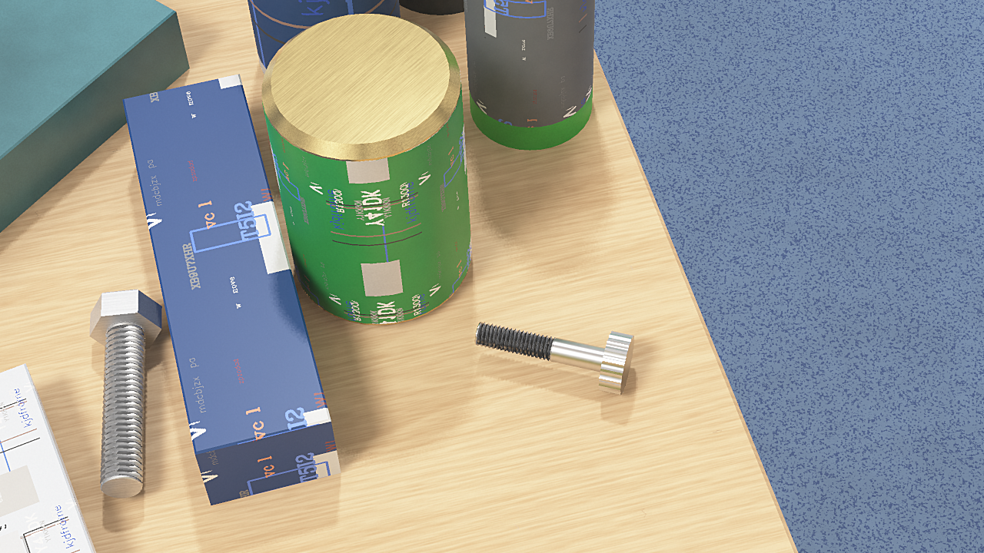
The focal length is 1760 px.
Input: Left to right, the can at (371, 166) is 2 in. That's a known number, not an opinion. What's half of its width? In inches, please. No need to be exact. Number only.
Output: 1
